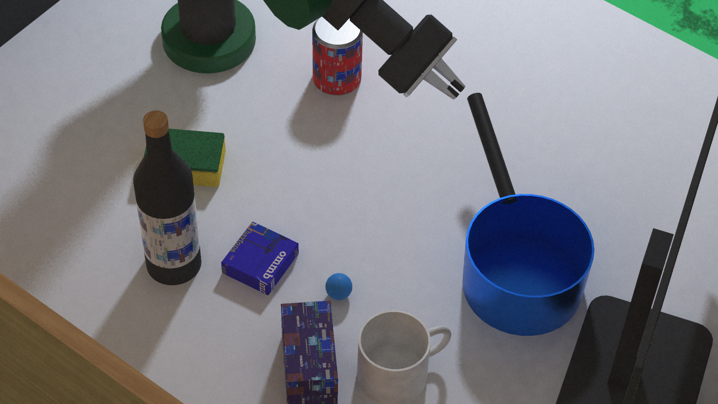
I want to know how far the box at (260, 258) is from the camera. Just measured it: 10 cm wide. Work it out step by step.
Physical span ≈ 10.0 cm (given)
Opposite edges: (234, 245), (285, 270)
Apparent span = √((285 − 234)² + (270 − 245)²) = 57 px
Focal length ≈ 1520 px
Distance = focal length × physical span / apparent span = 1520 × 10.0 / 57 = 266.7 cm
